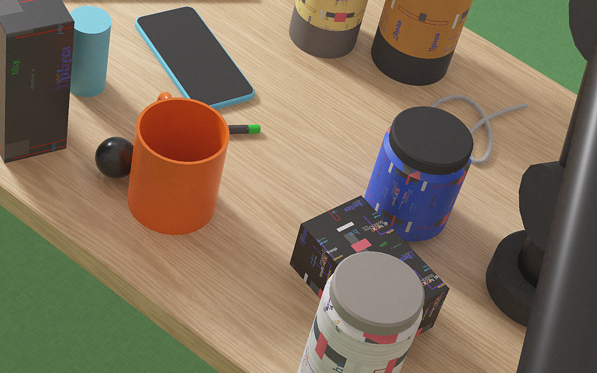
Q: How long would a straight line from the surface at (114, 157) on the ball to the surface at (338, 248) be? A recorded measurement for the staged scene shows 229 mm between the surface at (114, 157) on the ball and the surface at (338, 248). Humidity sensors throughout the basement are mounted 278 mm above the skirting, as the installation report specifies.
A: 229 mm
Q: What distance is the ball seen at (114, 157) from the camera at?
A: 1154 mm
